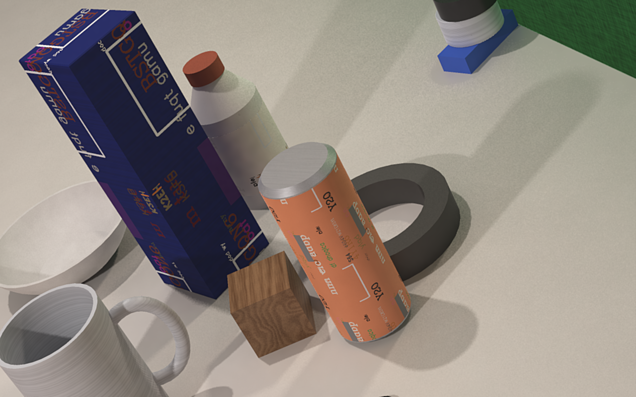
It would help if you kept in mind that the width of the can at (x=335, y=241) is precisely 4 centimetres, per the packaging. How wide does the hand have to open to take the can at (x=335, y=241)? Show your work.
True size = 4.0 cm (your figure)
So the width is 4.0 cm.
